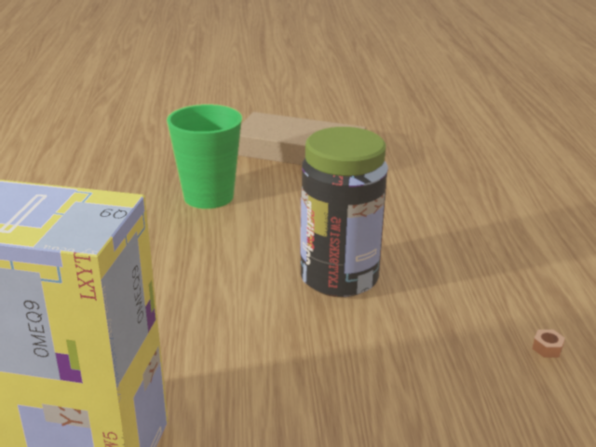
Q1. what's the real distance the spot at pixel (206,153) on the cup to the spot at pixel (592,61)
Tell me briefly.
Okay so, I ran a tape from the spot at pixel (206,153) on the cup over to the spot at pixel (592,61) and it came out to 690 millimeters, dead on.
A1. According to the information above, 690 millimeters.

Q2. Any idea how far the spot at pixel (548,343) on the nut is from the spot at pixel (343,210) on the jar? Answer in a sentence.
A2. It comes to 178 millimeters.

